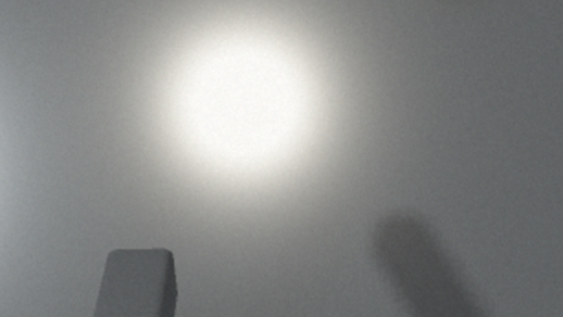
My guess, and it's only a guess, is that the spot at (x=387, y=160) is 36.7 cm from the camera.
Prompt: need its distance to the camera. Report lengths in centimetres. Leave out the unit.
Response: 30.4

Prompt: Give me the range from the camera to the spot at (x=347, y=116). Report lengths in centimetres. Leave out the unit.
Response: 30.3

